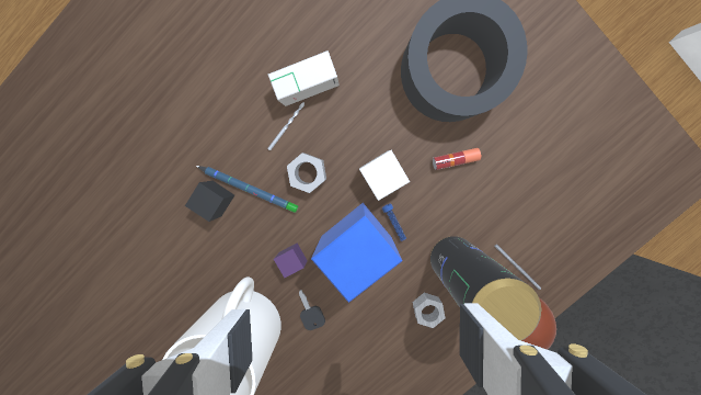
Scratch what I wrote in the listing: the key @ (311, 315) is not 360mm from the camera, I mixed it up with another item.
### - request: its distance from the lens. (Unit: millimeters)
364mm

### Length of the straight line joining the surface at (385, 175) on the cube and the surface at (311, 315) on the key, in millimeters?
195mm

